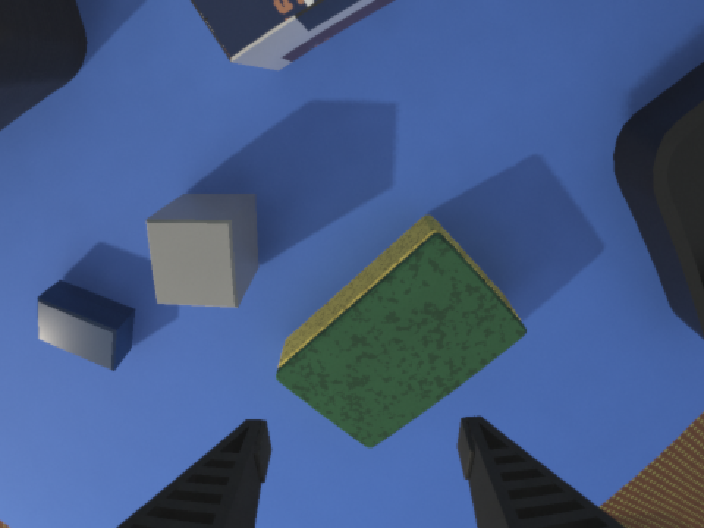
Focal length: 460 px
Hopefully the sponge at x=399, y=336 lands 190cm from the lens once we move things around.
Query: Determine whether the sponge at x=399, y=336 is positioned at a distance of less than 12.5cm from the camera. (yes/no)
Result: No
